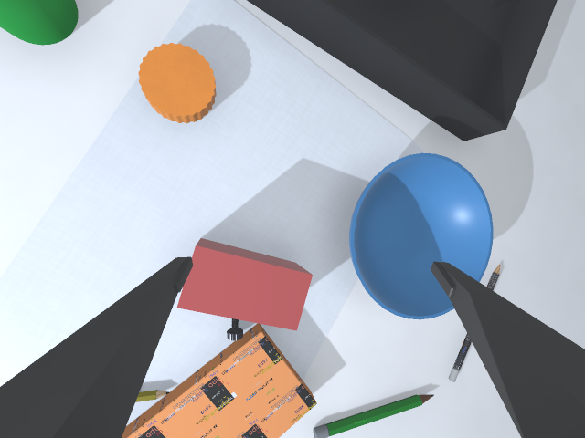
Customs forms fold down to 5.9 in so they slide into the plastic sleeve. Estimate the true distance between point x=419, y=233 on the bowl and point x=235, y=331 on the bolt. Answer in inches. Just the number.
8.3
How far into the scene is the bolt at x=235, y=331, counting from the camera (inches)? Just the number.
9.8
